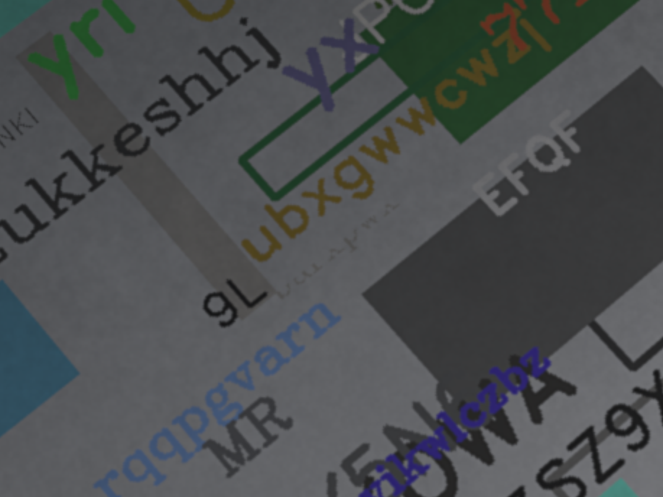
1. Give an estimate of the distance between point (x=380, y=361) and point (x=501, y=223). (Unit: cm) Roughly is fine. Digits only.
2
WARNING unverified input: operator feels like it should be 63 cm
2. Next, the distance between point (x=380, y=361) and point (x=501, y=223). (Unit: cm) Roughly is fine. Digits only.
2
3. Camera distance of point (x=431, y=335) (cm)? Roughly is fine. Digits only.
25
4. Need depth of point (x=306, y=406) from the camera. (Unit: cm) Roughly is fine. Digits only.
25
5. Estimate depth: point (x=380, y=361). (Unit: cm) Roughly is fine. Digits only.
25
